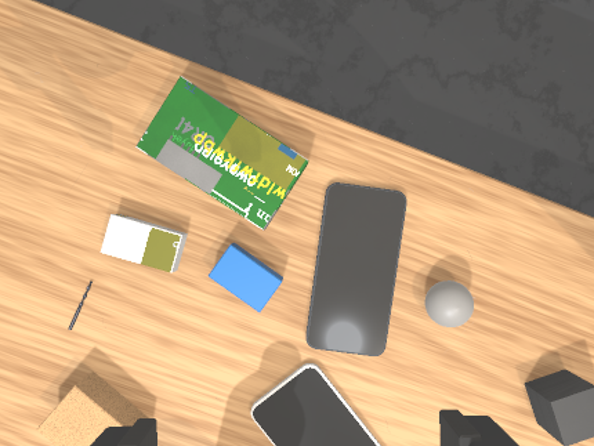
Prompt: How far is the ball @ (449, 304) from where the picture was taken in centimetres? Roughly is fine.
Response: ~34 cm

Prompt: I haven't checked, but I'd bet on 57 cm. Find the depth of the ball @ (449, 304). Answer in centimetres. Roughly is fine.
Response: ~34 cm

